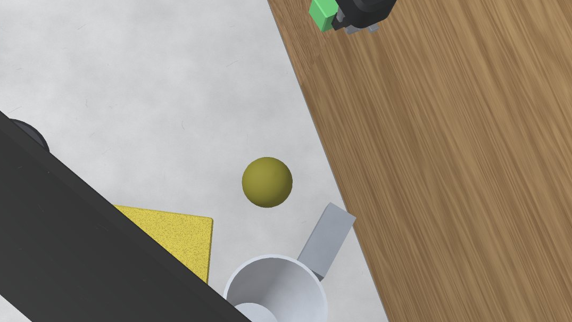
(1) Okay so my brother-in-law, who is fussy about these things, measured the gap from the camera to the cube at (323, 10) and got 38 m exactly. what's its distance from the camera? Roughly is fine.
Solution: Roughly 38 inches. The 38 m figure must have the wrong number or unit.
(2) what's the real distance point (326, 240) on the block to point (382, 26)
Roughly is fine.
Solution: 28 inches
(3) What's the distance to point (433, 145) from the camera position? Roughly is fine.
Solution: 61 inches
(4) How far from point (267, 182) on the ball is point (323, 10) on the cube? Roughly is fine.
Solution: 7 inches
